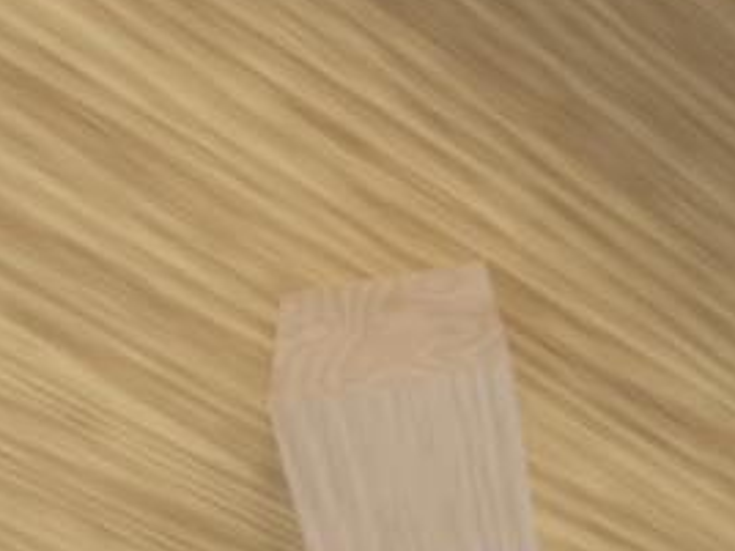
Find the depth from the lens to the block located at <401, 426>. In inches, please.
6.3

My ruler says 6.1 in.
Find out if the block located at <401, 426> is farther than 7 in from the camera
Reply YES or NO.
NO

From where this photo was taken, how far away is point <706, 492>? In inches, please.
8.1

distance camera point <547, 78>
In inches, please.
6.7

